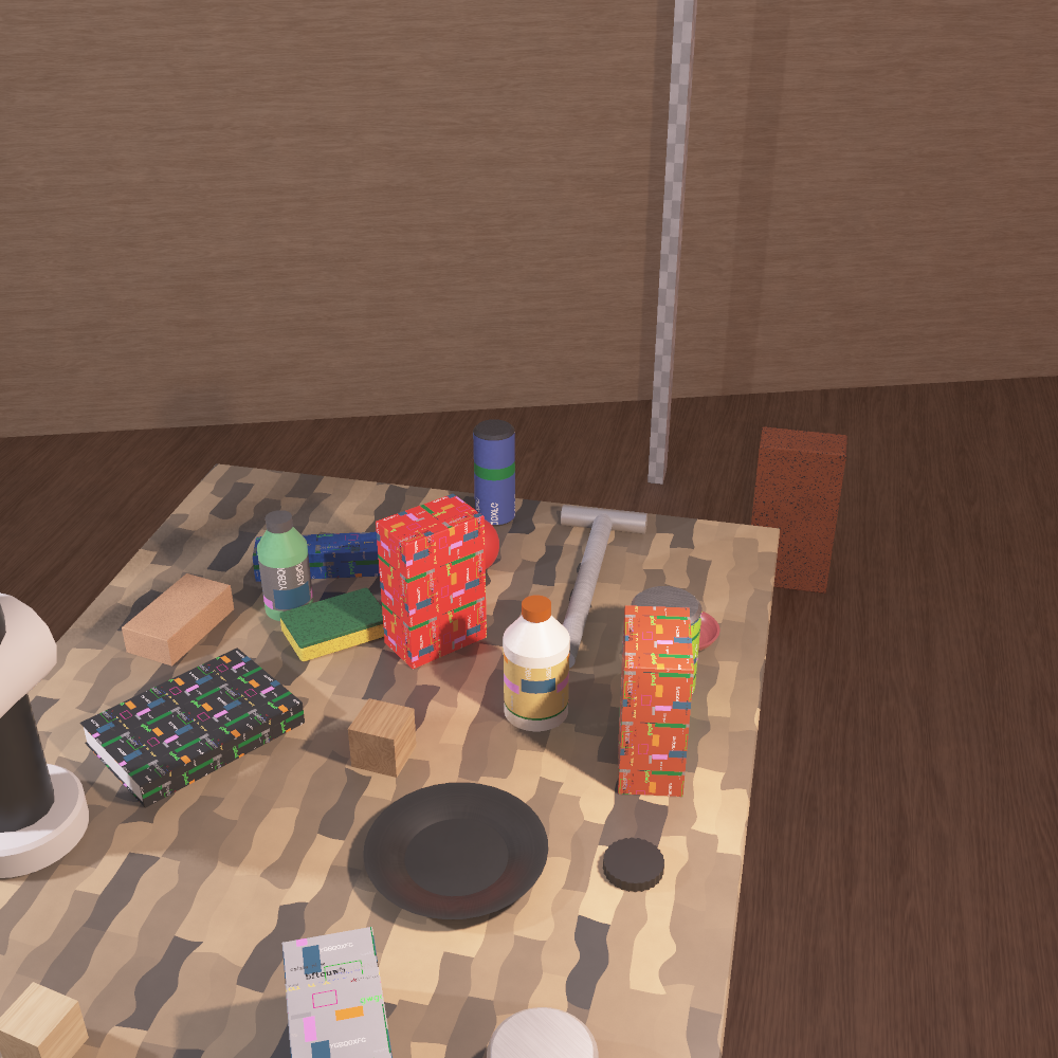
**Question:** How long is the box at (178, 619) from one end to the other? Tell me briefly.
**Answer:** Roughly 0.13 m.

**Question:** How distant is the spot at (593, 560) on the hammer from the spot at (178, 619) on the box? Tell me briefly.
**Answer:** Roughly 0.49 m in a straight line.

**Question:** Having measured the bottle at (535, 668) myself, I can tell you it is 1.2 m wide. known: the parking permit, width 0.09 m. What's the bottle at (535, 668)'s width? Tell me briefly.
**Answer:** About 0.07 m, going by the photo. Is 1.2 m a typo?

